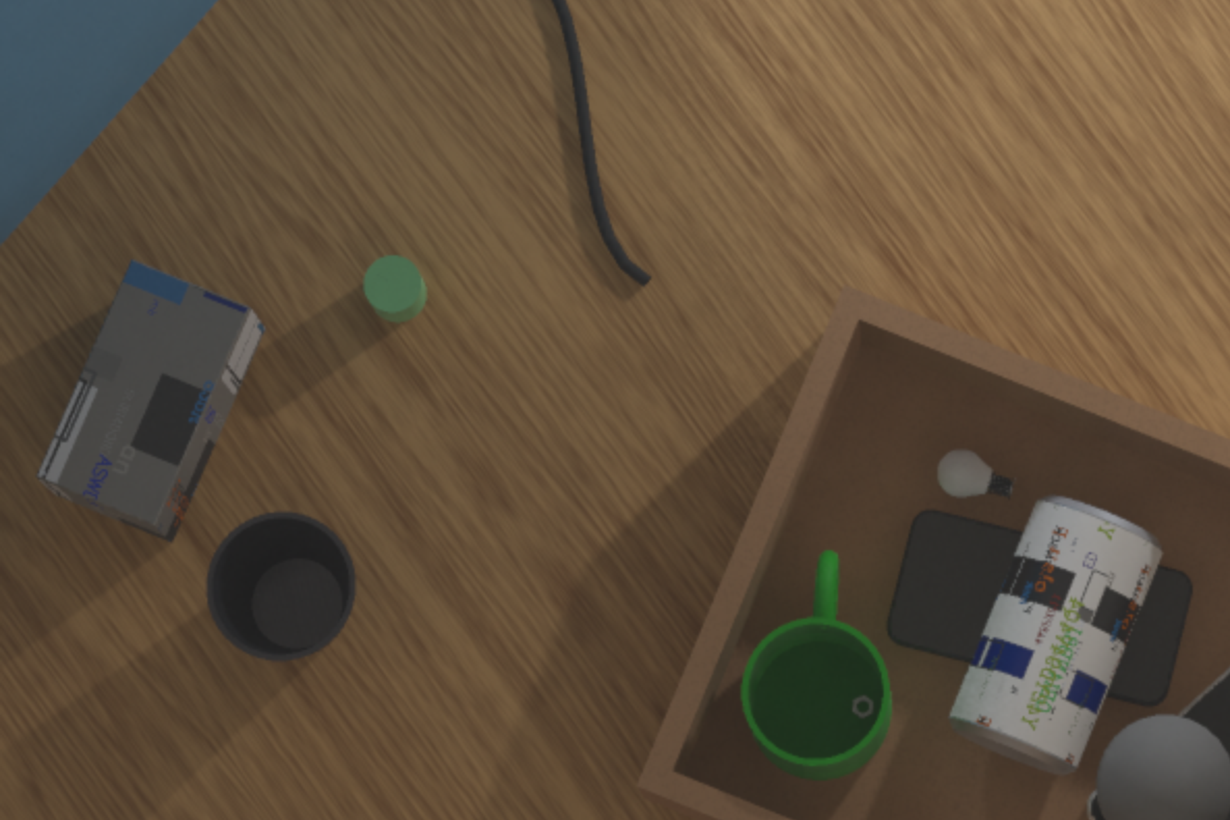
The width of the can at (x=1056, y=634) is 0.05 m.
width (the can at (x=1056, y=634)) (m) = 0.05
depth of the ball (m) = 2.31
